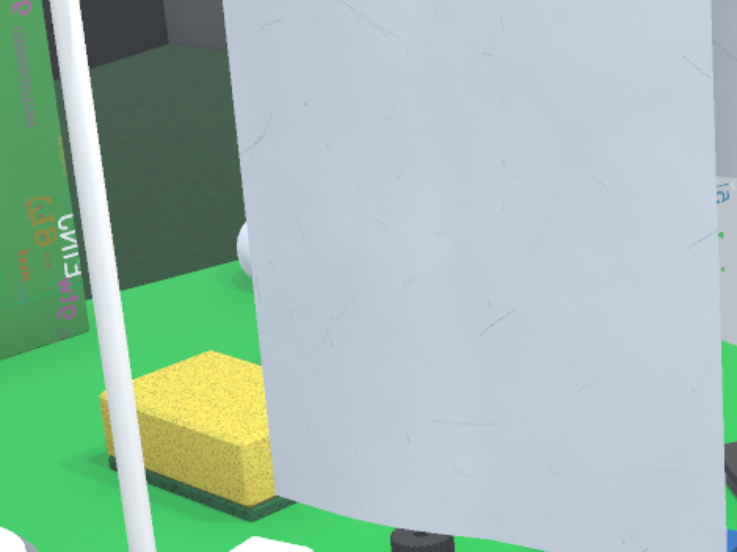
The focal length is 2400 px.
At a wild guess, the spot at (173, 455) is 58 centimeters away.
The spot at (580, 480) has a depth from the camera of 73.4 centimeters.
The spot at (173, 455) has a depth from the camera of 102.2 centimeters.
